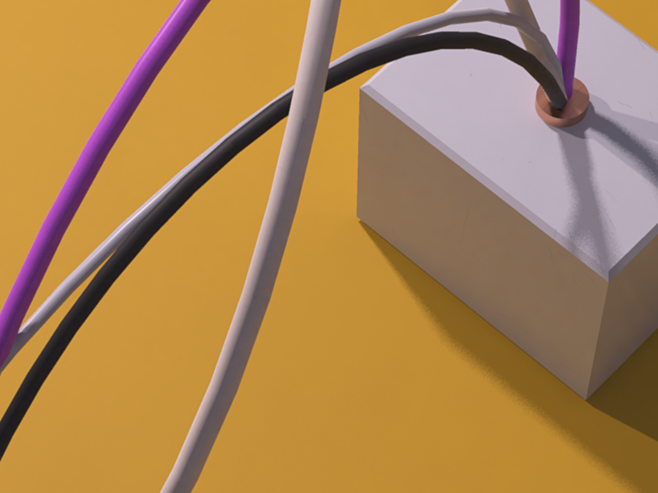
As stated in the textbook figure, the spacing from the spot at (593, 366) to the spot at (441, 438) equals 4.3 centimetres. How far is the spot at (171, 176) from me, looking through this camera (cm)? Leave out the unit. 69.6
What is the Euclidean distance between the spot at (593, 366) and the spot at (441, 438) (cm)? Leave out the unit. 4.3
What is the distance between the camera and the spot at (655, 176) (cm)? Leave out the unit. 62.1
